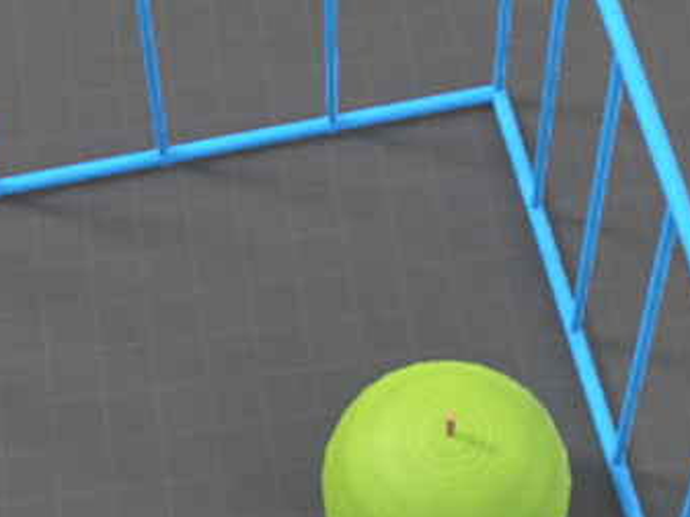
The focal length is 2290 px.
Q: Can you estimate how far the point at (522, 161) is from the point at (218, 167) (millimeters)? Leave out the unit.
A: 98
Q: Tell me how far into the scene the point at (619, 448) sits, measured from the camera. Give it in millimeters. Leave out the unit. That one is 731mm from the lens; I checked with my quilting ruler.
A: 731
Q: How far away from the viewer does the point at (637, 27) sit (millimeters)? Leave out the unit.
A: 839
